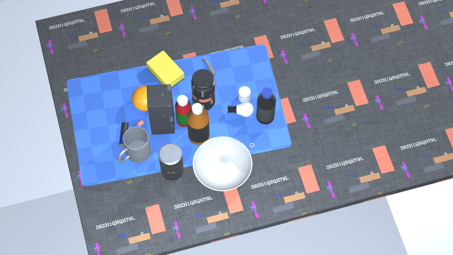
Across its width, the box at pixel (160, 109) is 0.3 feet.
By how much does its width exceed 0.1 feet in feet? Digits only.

0.2

